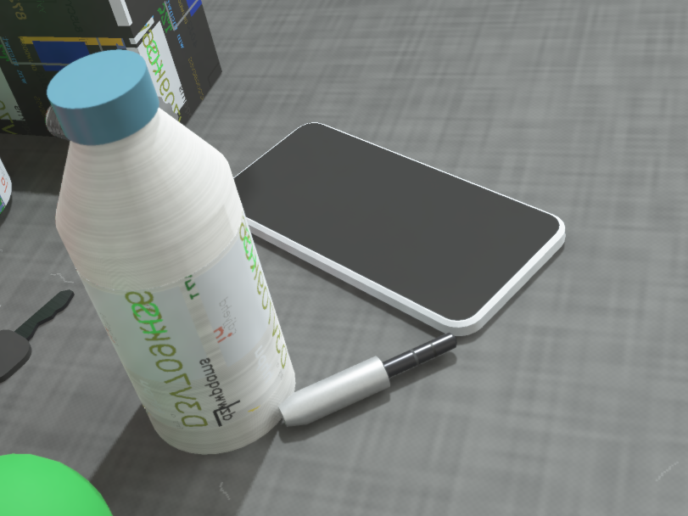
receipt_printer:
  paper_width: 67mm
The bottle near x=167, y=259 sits 300mm from the camera.
